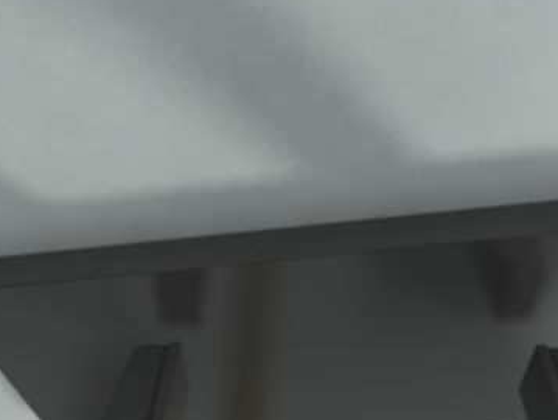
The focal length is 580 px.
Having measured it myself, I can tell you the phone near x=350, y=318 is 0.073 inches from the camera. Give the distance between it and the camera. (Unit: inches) It looks closer to 4.6 inches, so I'd double-check that 0.073 inches.
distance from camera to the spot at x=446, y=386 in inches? 5.2 inches
